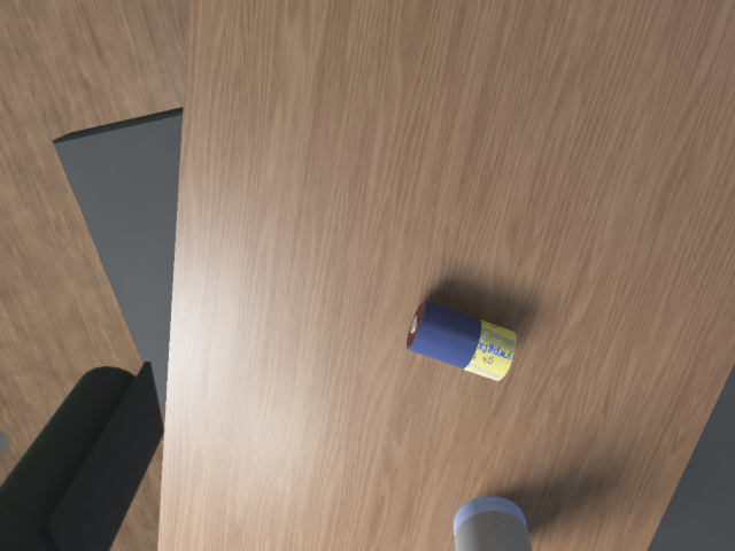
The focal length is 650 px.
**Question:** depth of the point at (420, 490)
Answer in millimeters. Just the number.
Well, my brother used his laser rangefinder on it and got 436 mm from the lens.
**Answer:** 436

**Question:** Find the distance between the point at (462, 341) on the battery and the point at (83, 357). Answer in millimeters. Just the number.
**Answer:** 1180

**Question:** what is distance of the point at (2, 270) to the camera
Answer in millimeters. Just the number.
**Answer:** 1271

